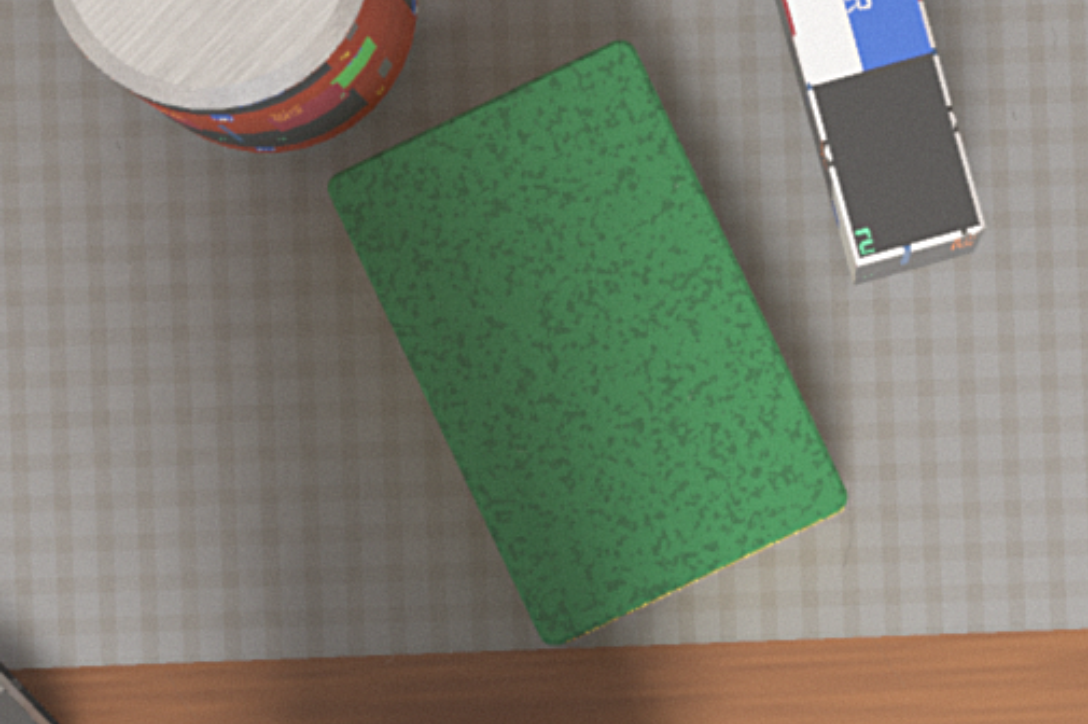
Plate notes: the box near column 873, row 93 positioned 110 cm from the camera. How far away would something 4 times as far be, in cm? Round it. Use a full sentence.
It works out to 440 cm.
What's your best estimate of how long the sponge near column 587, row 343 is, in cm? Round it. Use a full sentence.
The overall length of the sponge near column 587, row 343 works out to 11 cm.
